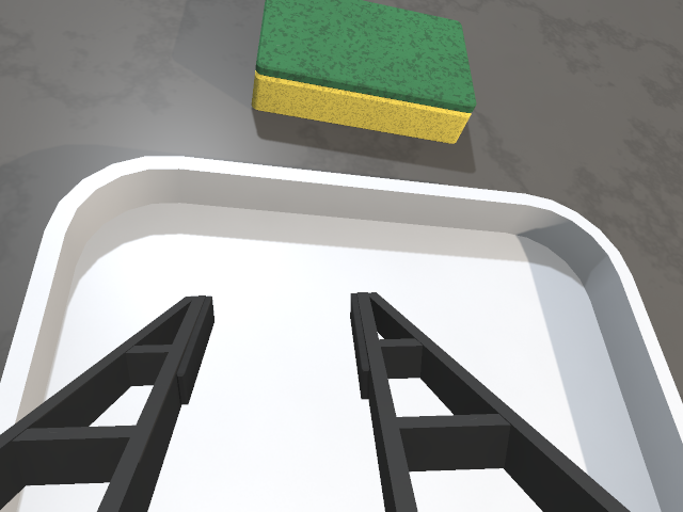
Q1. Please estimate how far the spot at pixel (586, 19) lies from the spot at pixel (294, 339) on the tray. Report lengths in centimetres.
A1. 35.6 cm

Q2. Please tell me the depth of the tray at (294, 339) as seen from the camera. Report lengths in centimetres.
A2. 22.2 cm

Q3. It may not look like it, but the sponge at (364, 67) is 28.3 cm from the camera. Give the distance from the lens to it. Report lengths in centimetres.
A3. 28.3 cm

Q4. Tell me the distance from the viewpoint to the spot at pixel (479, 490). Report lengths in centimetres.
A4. 20.5 cm

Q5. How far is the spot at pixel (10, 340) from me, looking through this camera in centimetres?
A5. 20 cm

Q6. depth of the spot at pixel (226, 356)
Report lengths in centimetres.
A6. 21.2 cm

